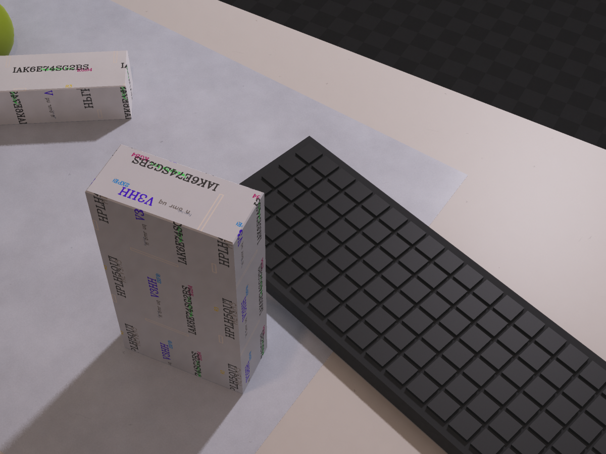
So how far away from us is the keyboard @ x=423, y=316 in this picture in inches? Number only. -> 26.1
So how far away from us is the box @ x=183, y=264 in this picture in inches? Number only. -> 21.3
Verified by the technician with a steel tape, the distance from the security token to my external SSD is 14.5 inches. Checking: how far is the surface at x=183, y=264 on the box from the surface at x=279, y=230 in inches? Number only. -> 7
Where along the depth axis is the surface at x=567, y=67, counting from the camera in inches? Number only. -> 80.3
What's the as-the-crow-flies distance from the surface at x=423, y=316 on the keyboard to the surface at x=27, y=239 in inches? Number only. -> 12.3
